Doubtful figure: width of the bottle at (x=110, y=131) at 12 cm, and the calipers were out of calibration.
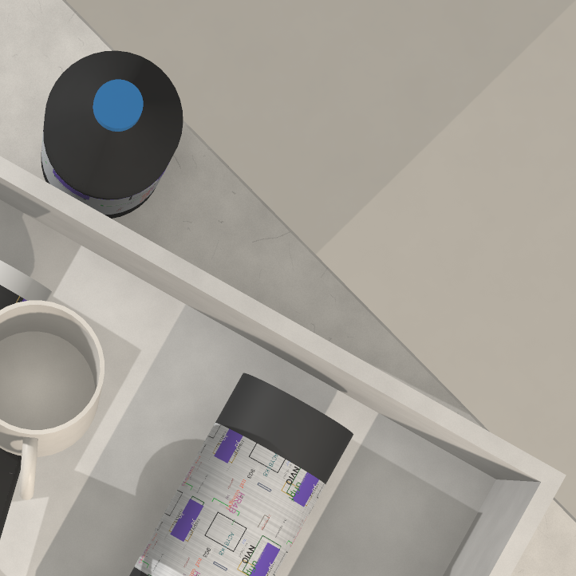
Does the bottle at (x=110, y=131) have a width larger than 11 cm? no
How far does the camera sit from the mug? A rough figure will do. Looks like 187 cm.
